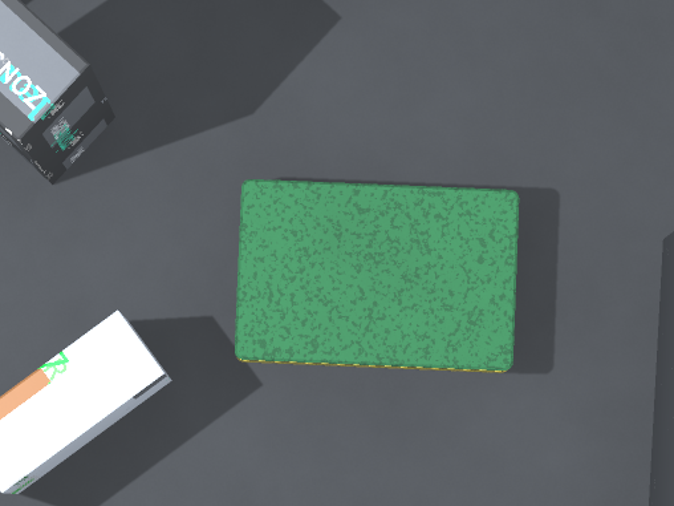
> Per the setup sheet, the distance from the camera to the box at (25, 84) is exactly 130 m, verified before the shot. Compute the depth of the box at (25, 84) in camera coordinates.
About 1.42 m, going by the photo. Is 130 m a typo?
